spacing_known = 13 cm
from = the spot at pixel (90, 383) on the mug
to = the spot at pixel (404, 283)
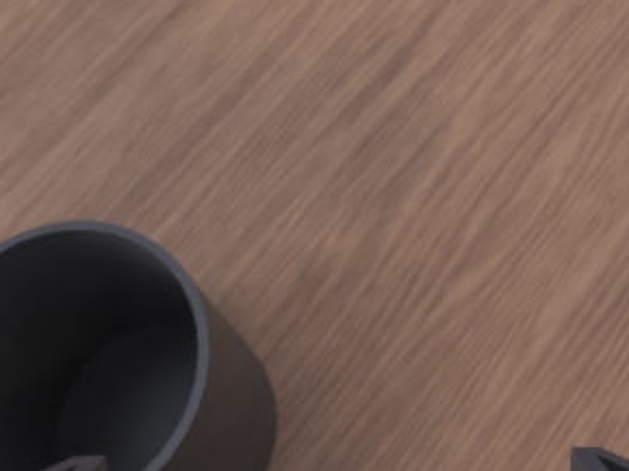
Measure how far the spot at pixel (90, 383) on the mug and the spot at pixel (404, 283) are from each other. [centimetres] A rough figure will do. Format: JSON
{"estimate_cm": 13}

